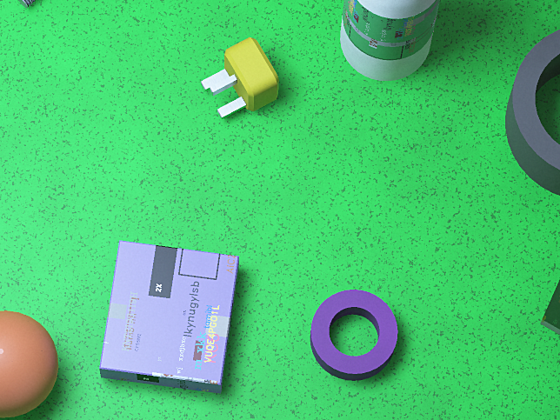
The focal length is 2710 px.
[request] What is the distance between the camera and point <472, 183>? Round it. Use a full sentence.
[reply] The camera is separated from point <472, 183> by 1.8 metres.
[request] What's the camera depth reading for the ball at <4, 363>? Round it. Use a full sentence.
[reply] The distance between the lens and the ball at <4, 363> is 1.7 metres.
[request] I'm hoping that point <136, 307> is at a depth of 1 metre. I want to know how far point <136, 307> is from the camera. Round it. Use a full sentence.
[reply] The camera is separated from point <136, 307> by 1.7 metres.
